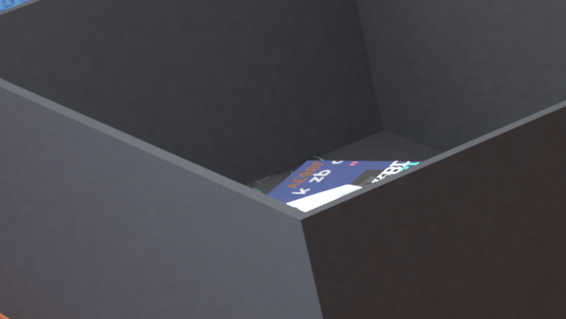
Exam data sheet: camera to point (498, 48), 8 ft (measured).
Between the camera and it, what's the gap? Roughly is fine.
8 ft
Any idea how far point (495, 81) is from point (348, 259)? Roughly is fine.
2 ft
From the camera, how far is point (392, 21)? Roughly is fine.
8 ft
